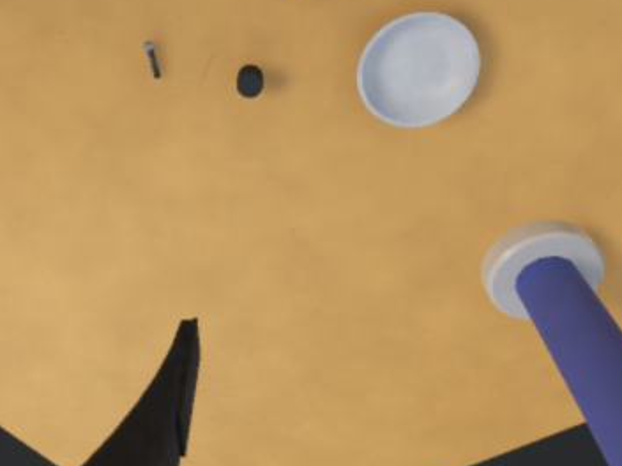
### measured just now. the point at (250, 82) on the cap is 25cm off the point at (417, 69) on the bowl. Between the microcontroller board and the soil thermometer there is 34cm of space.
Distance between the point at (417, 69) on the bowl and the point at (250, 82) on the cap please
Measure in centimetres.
25cm

